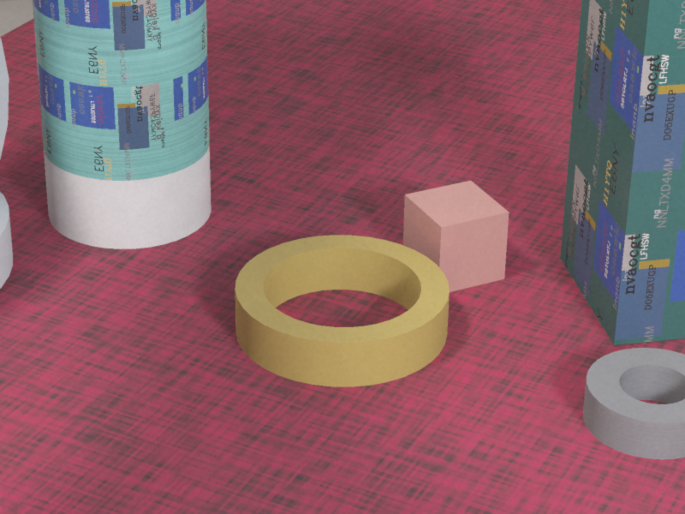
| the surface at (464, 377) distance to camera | 841 millimeters |
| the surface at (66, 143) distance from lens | 924 millimeters |
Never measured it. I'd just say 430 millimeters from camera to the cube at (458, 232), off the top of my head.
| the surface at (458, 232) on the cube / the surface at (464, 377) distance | 87 millimeters |
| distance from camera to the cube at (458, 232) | 894 millimeters |
